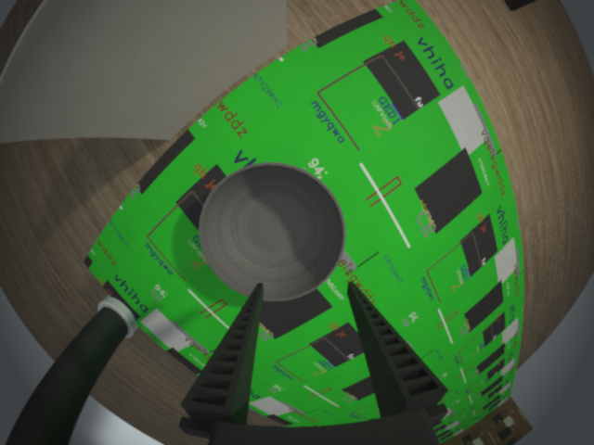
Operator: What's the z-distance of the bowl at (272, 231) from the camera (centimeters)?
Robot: 29.1
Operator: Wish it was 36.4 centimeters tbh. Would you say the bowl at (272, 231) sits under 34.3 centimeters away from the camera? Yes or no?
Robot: Yes
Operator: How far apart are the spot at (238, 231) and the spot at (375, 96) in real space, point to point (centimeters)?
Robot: 24.4
